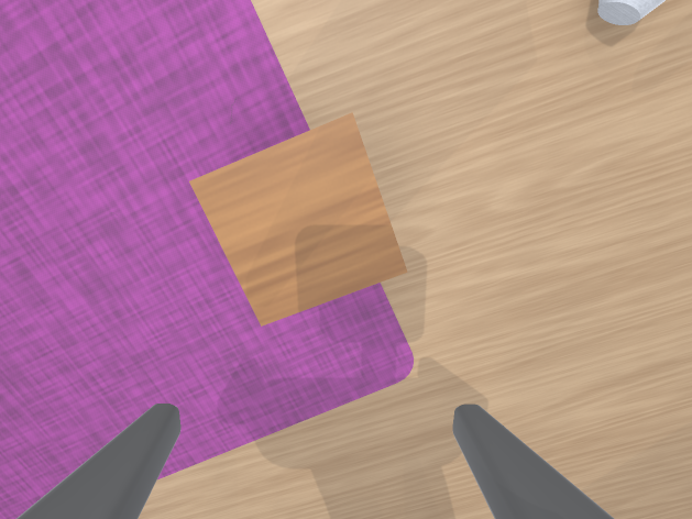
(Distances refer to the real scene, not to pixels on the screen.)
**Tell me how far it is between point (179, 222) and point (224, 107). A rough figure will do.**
5 centimeters

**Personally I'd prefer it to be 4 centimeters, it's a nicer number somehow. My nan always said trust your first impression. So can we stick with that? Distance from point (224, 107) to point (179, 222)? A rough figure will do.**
5 centimeters

